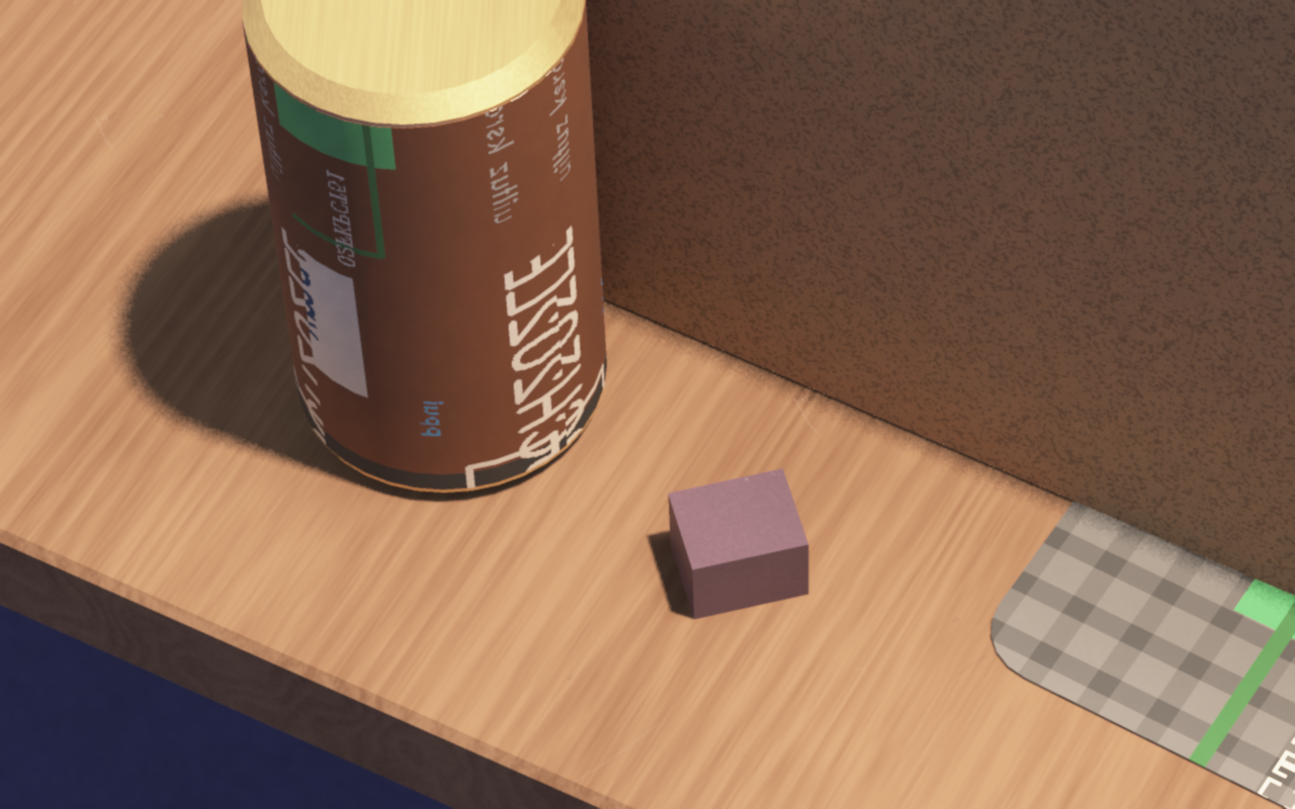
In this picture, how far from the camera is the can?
about 83 centimeters
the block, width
about 3 centimeters
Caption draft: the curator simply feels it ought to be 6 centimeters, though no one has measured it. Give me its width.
about 3 centimeters
